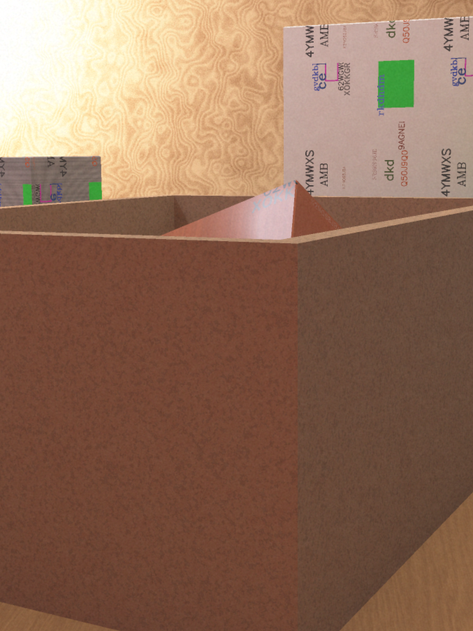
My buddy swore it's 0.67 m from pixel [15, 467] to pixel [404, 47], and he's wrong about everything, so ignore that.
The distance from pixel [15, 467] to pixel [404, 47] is 0.53 m.
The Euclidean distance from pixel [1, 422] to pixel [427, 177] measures 0.49 m.
